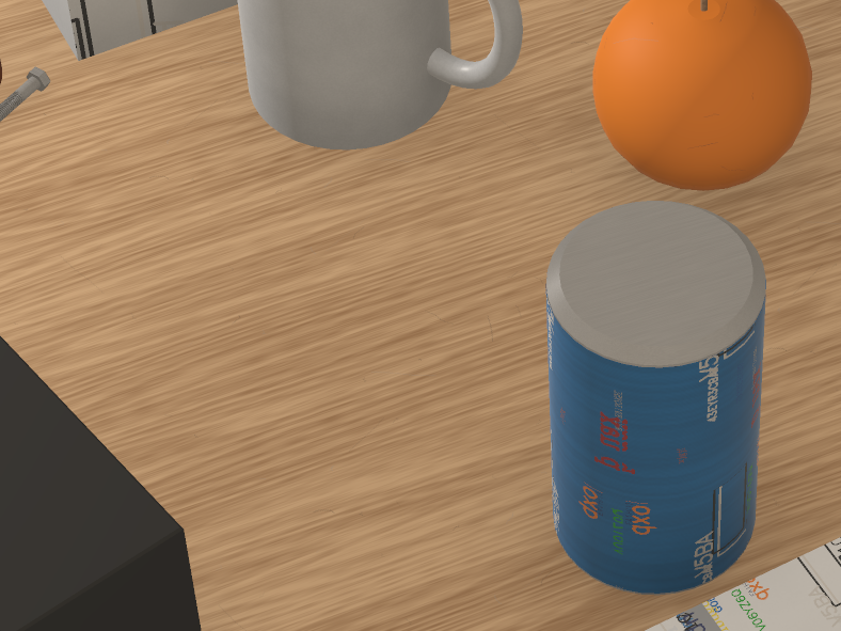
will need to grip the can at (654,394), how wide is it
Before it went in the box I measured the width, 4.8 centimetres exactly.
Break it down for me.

True size = 4.8 cm (your figure)
No estimate is needed, so the answer is 4.8 cm.
